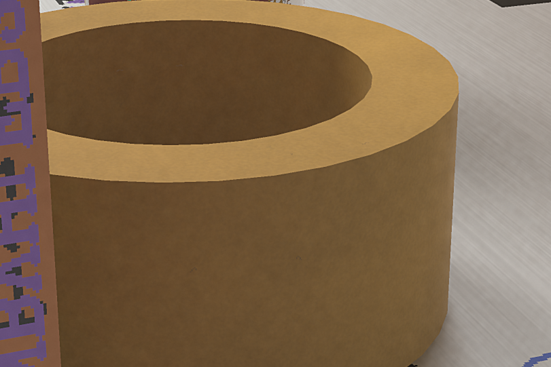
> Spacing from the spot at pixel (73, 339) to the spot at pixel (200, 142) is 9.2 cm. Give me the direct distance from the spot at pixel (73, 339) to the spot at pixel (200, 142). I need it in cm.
Straight line: 9.2 cm.
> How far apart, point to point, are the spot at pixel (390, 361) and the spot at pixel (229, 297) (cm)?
4.1 cm
